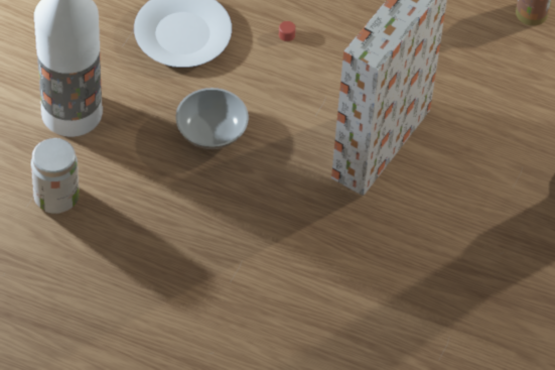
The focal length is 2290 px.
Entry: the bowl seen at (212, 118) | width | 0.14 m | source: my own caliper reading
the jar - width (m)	0.08
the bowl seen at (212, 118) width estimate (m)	0.14
